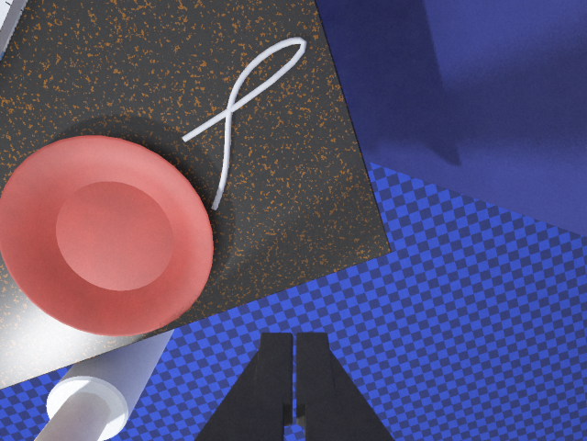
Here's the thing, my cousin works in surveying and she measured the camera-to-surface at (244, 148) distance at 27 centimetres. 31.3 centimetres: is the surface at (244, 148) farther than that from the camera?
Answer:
Nope.
